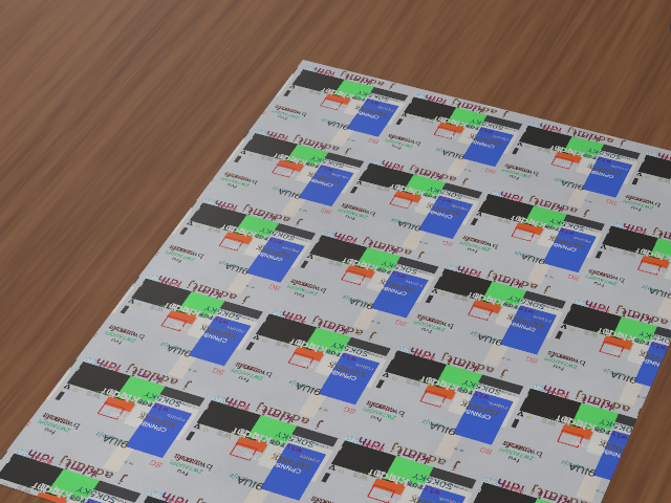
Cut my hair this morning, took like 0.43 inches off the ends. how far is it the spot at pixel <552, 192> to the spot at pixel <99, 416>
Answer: Close to 9.1 inches.
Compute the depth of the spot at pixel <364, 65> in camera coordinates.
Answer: That's 38.5 inches.
